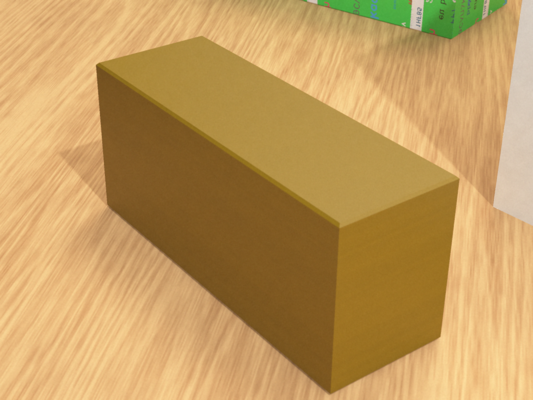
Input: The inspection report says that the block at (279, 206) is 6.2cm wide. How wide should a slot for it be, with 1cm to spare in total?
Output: 7.2cm
